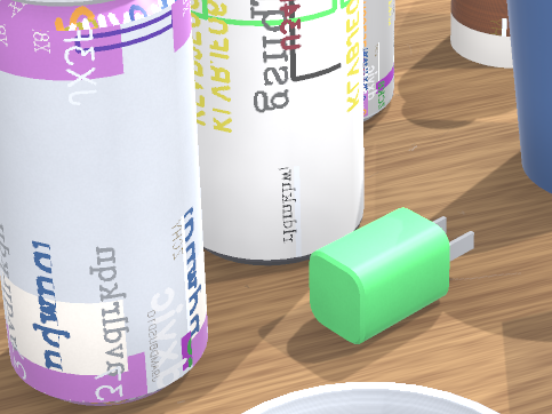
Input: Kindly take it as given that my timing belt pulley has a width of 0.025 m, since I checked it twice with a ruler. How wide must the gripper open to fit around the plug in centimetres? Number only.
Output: 3.2
